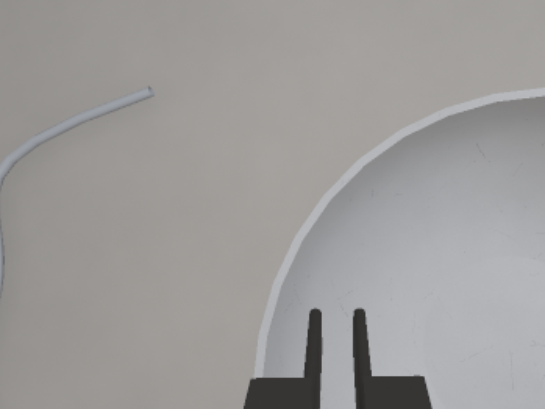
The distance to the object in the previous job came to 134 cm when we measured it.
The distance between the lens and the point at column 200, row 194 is 22 cm.
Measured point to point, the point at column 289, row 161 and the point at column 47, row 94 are 15 cm apart.
